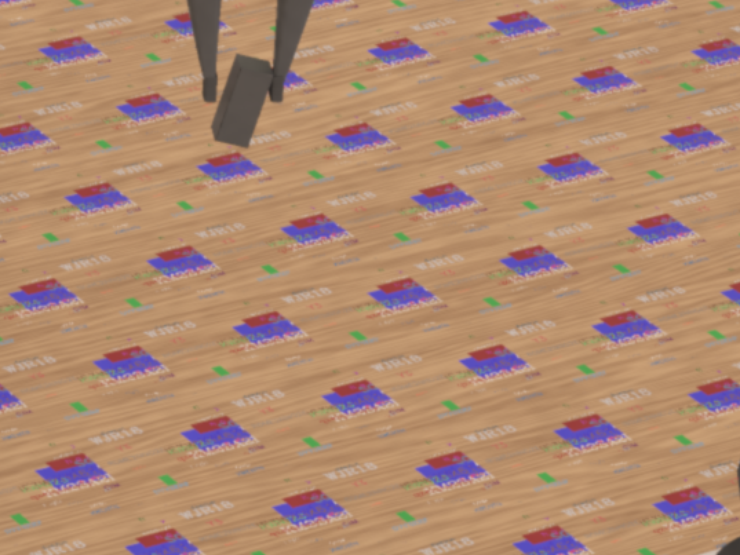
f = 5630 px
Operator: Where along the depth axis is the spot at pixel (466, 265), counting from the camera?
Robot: 6.5 metres
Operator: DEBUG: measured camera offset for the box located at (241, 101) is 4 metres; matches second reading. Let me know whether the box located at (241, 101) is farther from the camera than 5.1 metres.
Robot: nope
